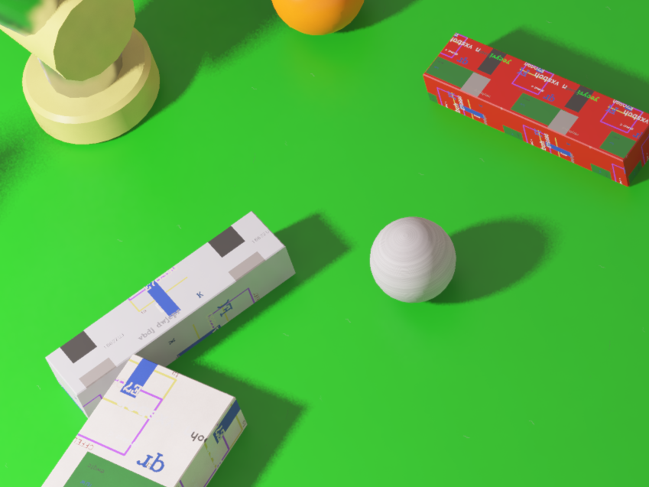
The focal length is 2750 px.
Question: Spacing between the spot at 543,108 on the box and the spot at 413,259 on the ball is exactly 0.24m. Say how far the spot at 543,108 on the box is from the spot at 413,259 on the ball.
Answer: 0.24m

